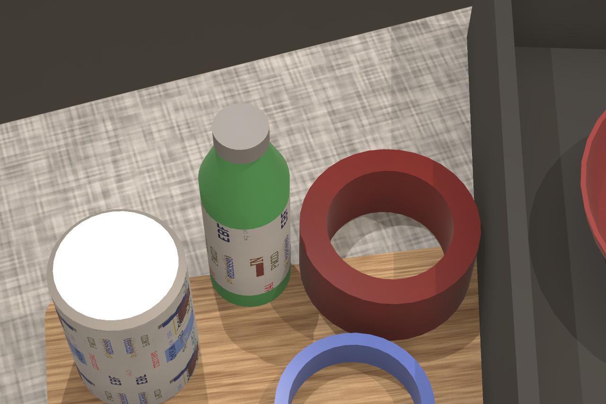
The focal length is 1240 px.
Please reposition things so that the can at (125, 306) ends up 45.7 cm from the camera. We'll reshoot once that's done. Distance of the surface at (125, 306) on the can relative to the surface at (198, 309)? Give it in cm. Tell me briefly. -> 12.6 cm
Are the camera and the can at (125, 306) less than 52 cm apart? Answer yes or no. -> No.
